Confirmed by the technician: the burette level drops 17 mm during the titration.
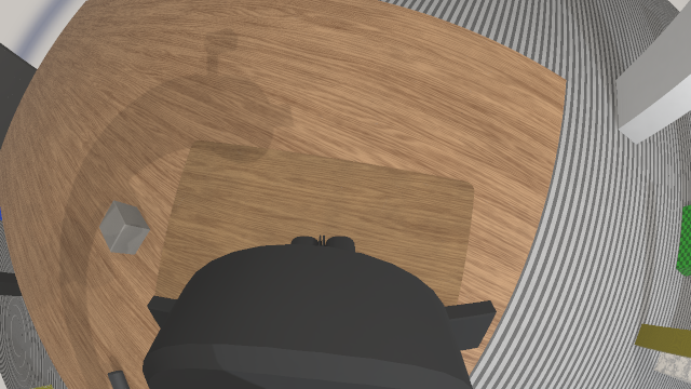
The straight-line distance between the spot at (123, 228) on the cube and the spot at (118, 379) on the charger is 223 mm.
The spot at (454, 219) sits 245 mm from the camera.
